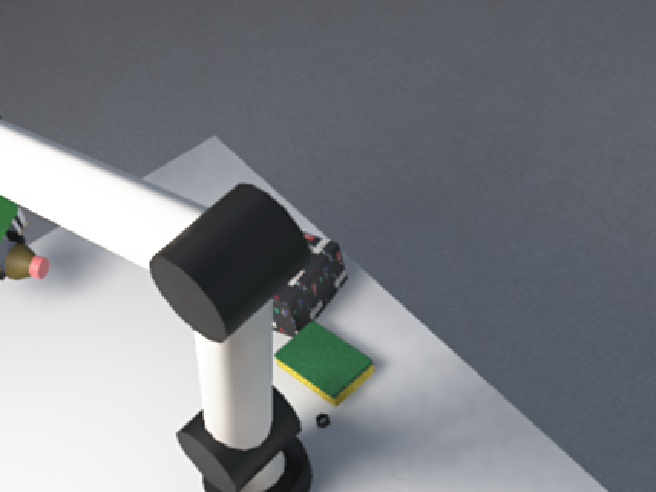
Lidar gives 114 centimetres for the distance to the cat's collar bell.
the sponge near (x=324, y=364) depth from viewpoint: 154 centimetres
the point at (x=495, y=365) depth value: 247.4 centimetres
